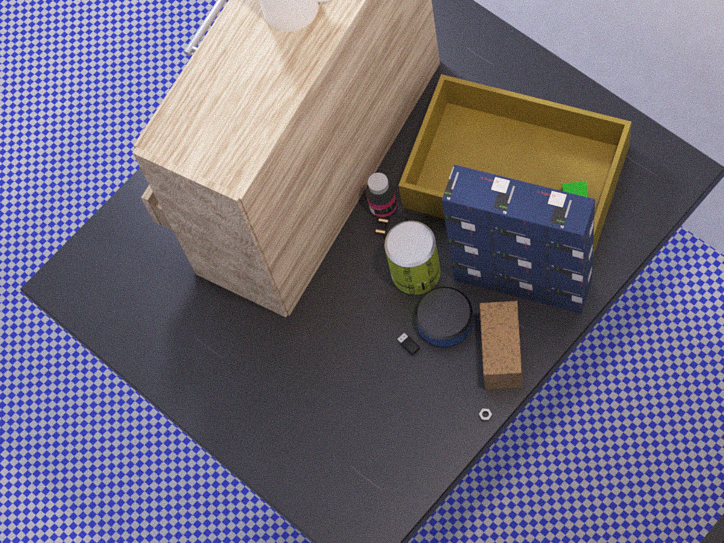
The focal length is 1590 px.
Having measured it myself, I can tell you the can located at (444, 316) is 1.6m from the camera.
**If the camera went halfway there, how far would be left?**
0.8m

